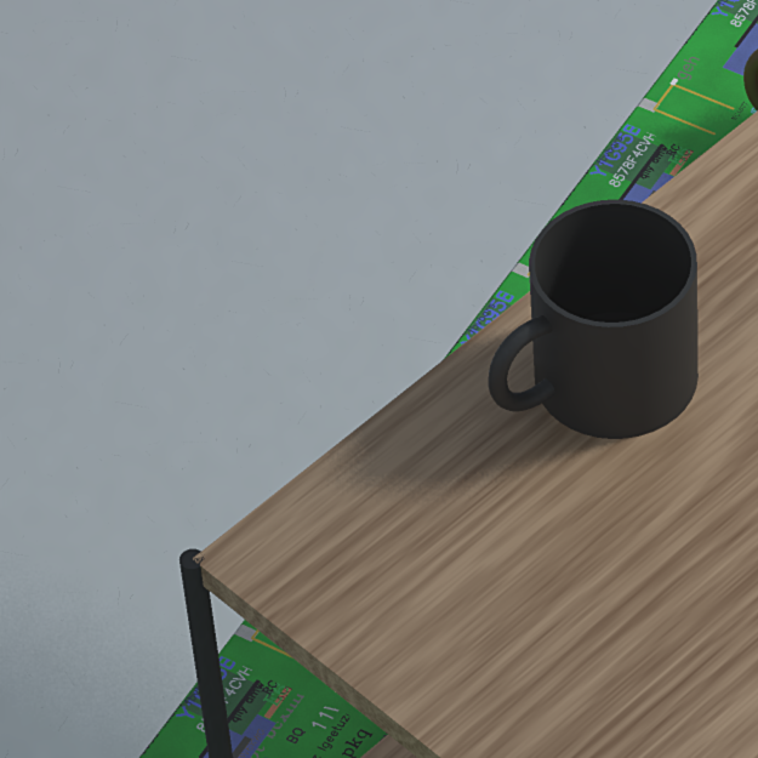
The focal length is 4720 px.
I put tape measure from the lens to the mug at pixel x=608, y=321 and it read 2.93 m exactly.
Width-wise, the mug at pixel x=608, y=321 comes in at 0.11 m.
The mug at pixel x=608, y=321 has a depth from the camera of 2.93 m.
